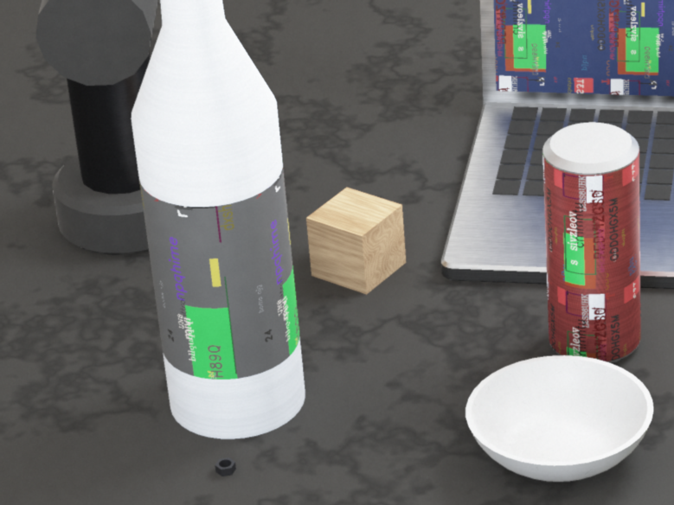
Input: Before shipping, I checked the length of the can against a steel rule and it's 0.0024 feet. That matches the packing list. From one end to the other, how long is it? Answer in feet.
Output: 0.0024 feet can't be right. It looks like about 0.4 feet.
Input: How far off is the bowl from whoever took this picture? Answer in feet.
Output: Roughly 4.7 feet from the viewpoint.
